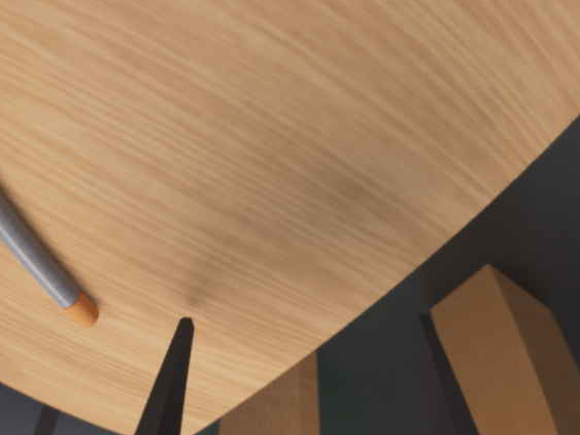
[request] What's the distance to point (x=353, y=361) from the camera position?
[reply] 59.2 inches
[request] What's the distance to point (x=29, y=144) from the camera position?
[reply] 3.9 inches
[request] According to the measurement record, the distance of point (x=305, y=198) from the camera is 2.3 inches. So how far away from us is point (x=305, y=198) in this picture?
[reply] 2.3 inches
